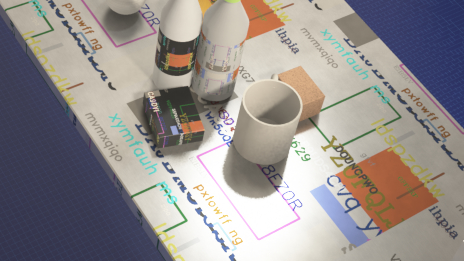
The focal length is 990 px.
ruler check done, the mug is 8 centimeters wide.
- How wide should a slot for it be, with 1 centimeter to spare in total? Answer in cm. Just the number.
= 9
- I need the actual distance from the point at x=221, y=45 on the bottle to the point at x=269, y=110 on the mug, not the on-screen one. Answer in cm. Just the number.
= 13
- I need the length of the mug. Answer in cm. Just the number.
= 12
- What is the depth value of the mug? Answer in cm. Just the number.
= 141
